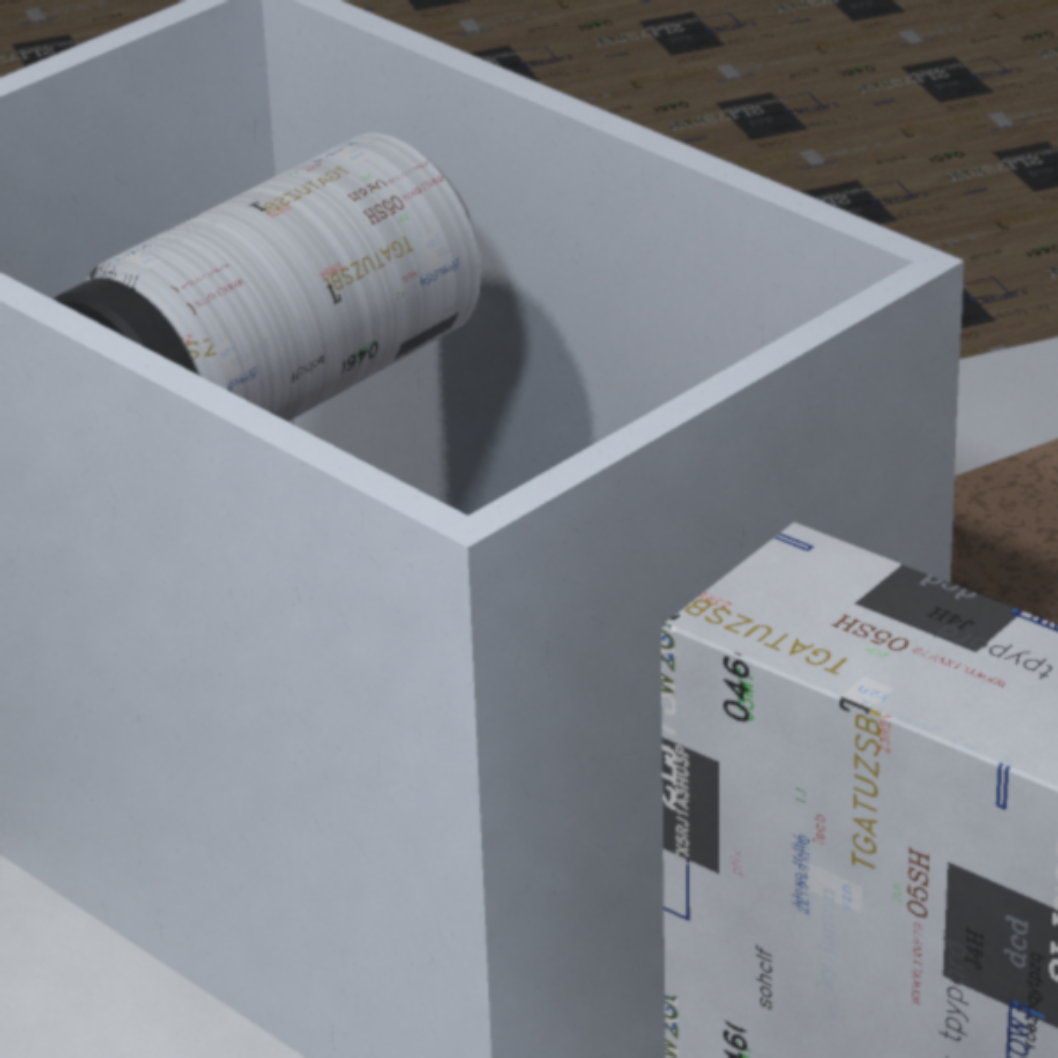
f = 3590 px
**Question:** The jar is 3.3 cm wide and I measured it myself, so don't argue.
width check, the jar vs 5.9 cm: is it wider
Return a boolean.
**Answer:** false

